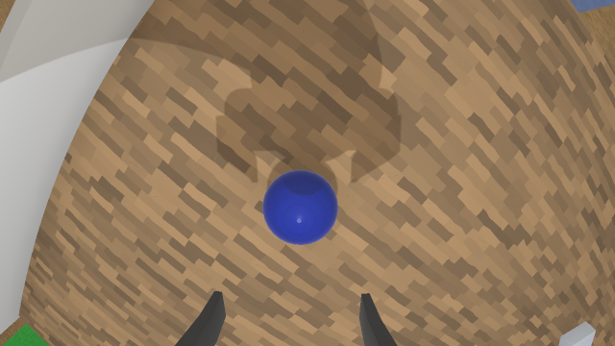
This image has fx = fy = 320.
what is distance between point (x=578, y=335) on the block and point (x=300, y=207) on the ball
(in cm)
Roughly 51.8 centimetres

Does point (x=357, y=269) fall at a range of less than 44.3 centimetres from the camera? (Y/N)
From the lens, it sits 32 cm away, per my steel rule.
Y

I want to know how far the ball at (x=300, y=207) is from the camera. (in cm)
Roughly 23.9 centimetres

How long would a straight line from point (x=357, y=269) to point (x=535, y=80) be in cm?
Roughly 28.2 centimetres

